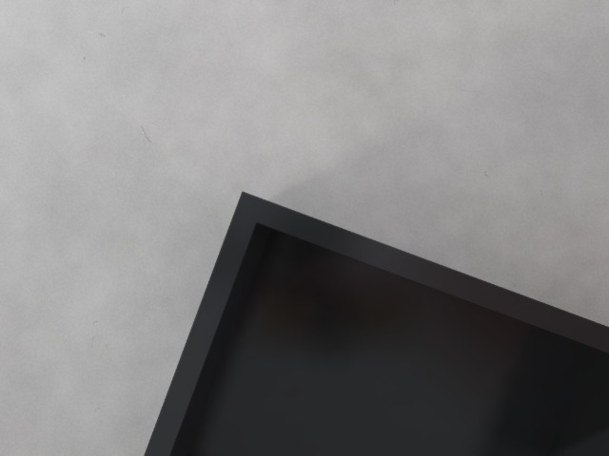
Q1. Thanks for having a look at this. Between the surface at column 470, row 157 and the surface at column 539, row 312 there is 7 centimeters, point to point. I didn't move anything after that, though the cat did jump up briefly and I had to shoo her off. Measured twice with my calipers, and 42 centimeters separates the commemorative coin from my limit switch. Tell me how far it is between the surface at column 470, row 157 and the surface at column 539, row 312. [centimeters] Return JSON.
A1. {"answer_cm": 7}

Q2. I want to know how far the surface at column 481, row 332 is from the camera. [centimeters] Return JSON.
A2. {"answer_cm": 17}

